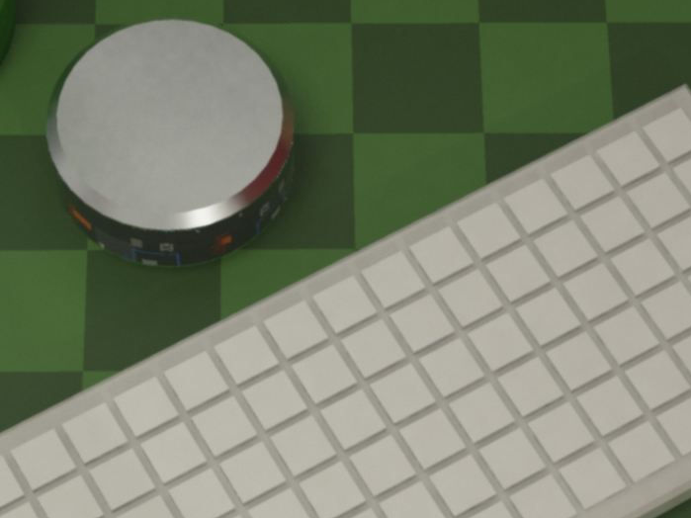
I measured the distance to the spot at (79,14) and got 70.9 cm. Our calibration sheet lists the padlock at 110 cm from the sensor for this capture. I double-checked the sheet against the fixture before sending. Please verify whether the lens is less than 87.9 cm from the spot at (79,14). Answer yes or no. Yes
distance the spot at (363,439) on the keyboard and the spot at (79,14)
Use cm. 15.2 cm
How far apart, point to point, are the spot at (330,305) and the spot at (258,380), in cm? 2.7 cm
